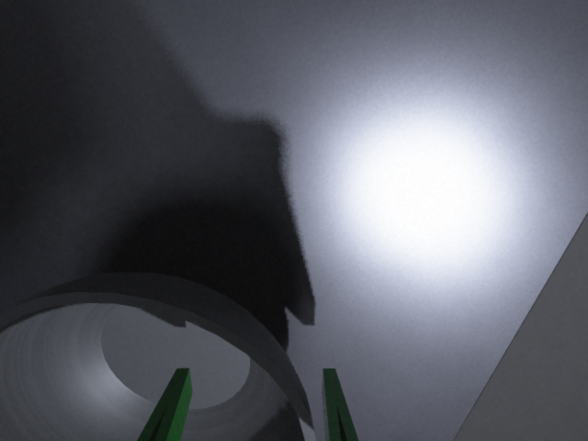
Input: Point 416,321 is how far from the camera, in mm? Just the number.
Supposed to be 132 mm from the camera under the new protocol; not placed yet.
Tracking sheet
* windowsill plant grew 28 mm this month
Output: 135
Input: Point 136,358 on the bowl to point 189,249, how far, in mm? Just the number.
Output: 48
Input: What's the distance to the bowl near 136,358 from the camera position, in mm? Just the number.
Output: 146
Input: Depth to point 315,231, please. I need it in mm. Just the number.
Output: 124
